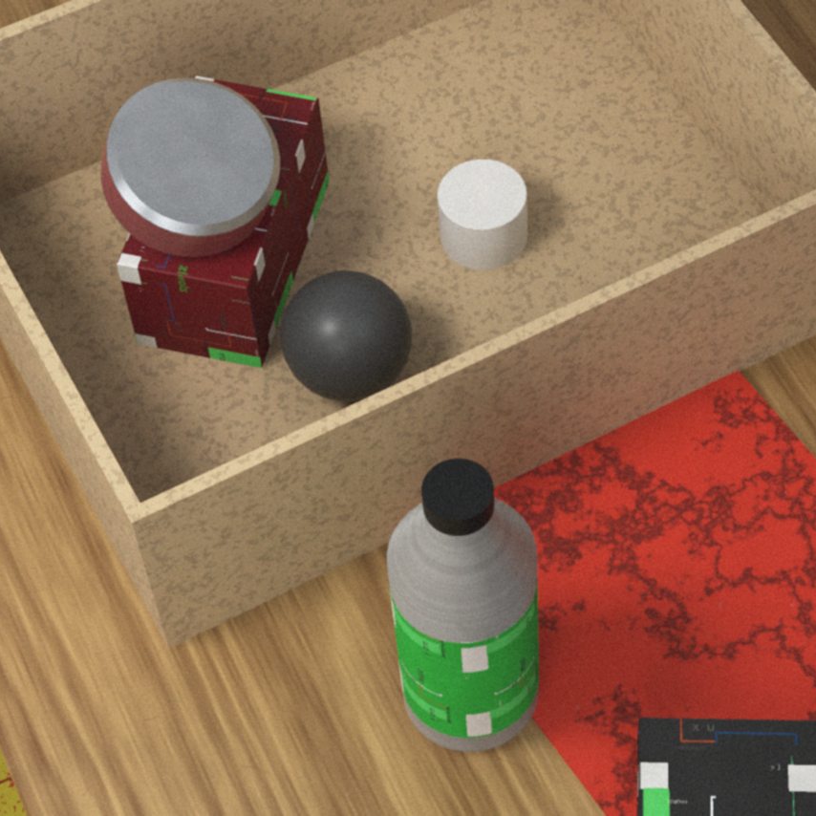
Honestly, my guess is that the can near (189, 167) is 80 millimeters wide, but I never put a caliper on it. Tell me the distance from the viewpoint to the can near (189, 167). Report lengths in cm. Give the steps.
Physical size ≈ 8.3 cm
Endpoints: (108, 134), (269, 199)
Size in the image = √((269 − 108)² + (199 − 134)²) = 174 px
Focal length ≈ 2360 px
Distance = focal length × physical size / size in the image = 2360 × 8.3 / 174 = 112.6 cm
